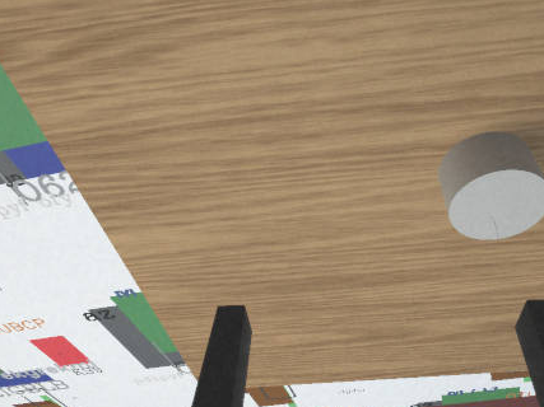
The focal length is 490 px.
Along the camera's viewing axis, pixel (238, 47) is 16 centimeters out.
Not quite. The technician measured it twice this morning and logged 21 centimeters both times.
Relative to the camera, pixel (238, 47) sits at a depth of 21 centimeters.
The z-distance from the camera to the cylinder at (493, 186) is 22 centimeters.
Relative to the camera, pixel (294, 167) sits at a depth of 26 centimeters.
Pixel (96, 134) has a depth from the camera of 25 centimeters.
